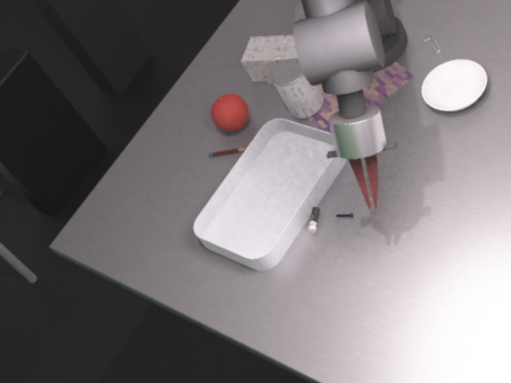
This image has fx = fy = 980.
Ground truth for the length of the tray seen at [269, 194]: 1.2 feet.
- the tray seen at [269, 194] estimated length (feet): 1.2
